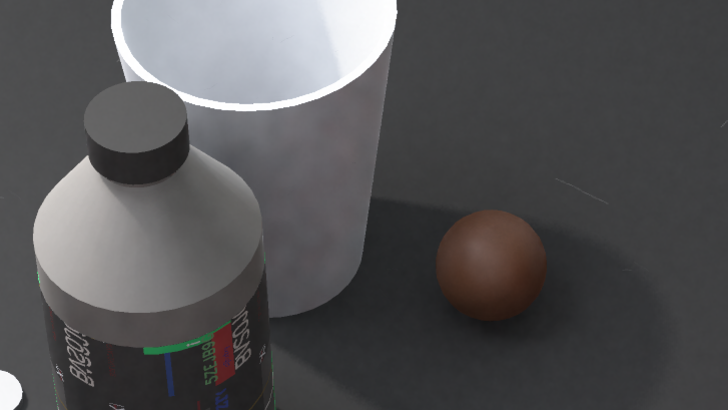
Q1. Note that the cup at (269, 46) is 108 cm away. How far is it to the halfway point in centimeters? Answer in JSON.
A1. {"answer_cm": 54}

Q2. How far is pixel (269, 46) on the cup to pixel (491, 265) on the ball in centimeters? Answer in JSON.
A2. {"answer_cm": 11.1}

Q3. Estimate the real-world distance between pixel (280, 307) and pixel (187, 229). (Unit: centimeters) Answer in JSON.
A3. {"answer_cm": 14.5}

